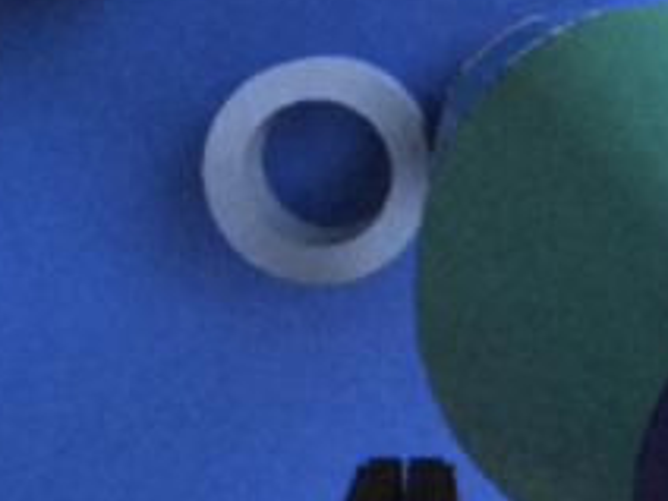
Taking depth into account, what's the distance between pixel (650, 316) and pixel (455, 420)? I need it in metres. It's about 0.036 m.
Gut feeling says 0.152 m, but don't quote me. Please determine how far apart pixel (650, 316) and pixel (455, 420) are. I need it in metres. approx 0.036 m
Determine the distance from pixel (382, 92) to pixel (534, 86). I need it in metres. Straight line: 0.106 m.
